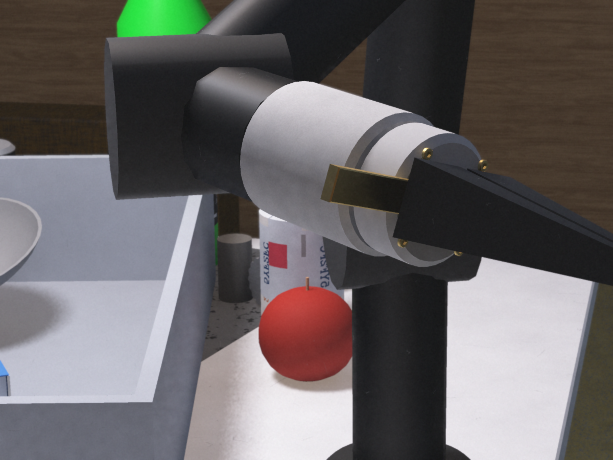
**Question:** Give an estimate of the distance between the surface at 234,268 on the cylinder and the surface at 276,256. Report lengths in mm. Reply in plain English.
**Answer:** Somewhere around 126 mm.

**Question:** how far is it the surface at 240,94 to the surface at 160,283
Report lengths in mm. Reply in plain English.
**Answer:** Around 802 mm.

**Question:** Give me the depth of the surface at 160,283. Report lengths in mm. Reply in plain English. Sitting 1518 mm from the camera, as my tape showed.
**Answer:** The depth is 1518 mm.

